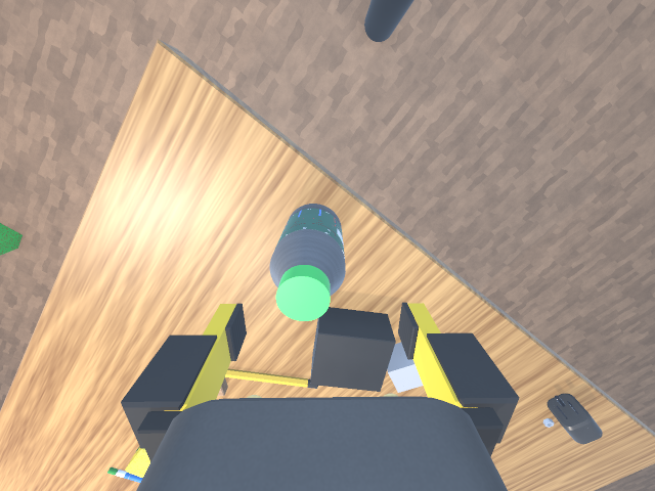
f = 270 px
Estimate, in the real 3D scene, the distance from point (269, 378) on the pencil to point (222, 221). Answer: approx. 19.4 centimeters
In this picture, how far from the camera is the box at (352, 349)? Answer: approx. 25.2 centimeters
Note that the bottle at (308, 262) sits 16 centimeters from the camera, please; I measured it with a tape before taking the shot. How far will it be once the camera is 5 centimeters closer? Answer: 11 centimeters
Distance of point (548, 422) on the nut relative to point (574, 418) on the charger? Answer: approx. 5.2 centimeters
